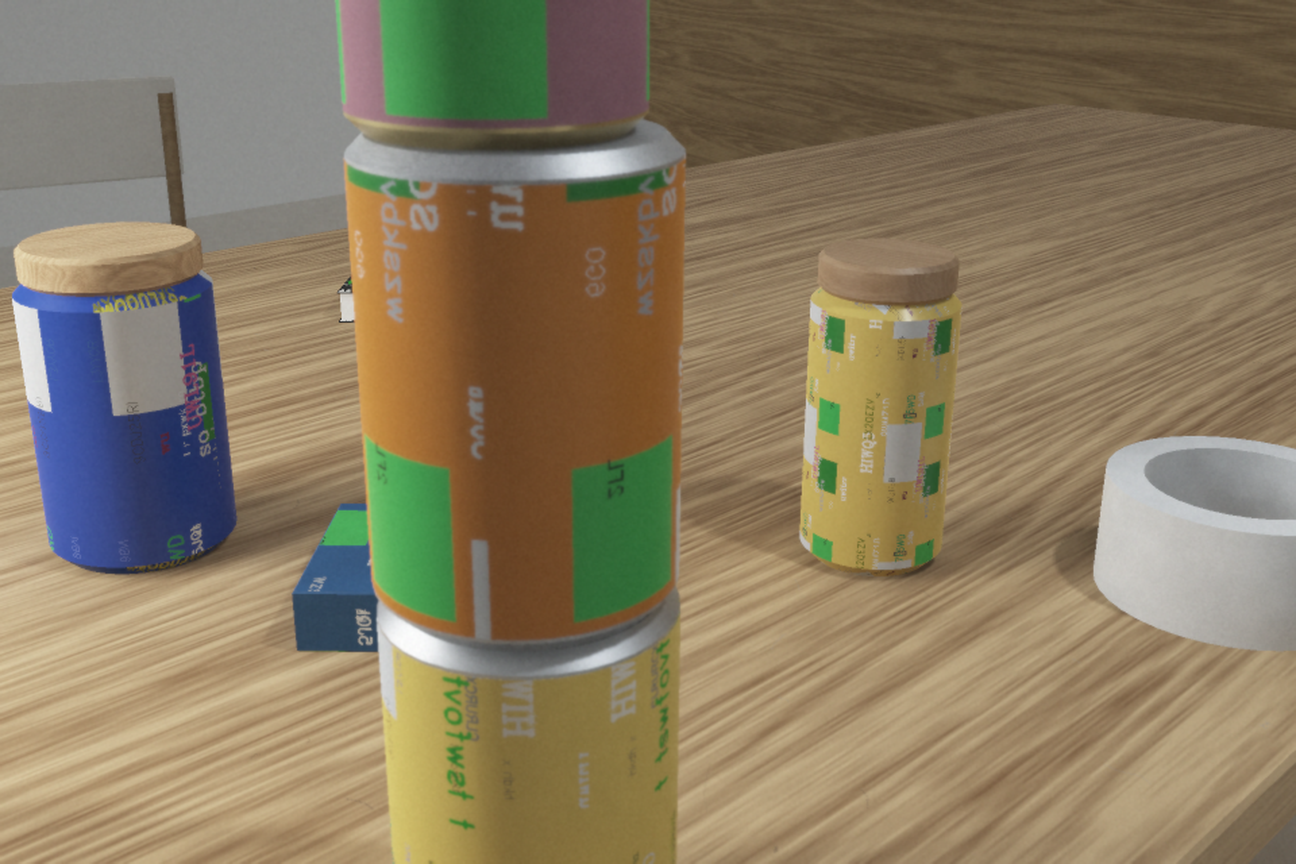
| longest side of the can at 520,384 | 10.9cm |
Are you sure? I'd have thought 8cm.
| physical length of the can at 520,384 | 10.9cm |
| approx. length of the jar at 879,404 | 13.9cm |
